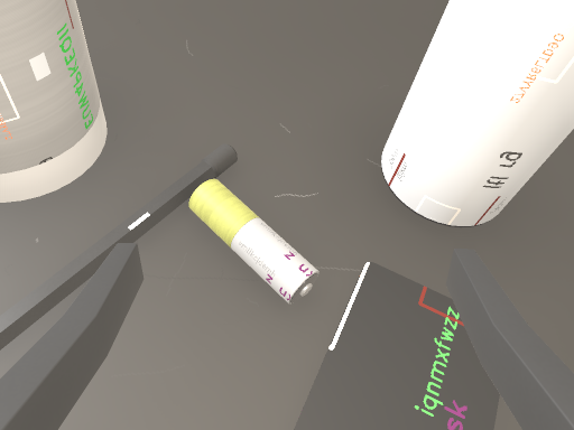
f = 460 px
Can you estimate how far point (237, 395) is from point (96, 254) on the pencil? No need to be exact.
Roughly 6 centimeters.

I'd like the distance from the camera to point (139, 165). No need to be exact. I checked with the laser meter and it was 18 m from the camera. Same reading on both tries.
18 m can't be right. It looks like about 18 centimeters.

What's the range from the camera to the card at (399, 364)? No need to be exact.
Roughly 14 centimeters.

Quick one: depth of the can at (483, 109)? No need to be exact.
Roughly 13 centimeters.

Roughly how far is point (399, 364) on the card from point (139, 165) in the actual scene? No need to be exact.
Roughly 12 centimeters.

